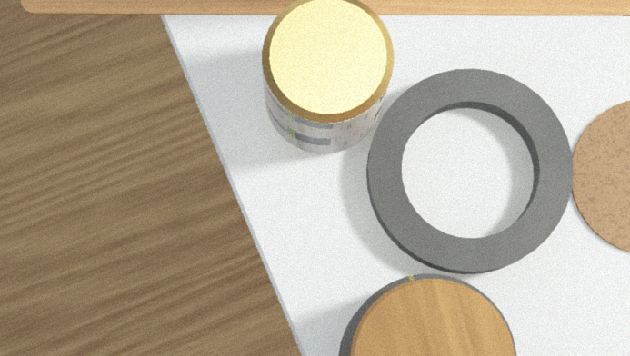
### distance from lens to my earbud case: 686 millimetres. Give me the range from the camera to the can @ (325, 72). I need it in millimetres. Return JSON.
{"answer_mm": 845}

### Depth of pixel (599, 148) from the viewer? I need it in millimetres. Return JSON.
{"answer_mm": 962}

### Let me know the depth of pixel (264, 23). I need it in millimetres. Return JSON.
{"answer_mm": 972}

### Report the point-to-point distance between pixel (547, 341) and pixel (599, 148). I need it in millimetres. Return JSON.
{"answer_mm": 113}

